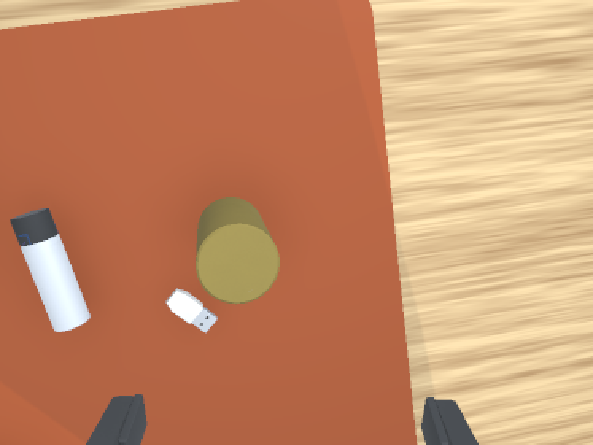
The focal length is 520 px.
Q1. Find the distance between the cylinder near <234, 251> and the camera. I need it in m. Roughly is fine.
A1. 0.25 meters

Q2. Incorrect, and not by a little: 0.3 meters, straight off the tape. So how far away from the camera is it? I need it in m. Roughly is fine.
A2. 0.3 meters

